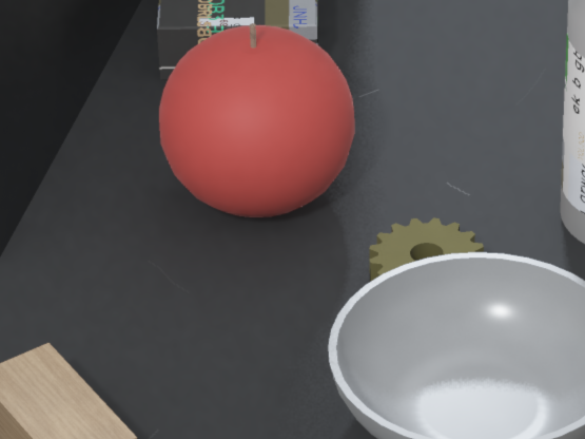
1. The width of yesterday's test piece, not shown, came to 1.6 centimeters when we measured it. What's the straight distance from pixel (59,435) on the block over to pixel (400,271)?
15.2 centimeters.
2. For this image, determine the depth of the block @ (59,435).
100.3 centimeters.
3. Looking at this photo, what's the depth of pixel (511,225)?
114 centimeters.
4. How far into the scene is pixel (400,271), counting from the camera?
106.6 centimeters.
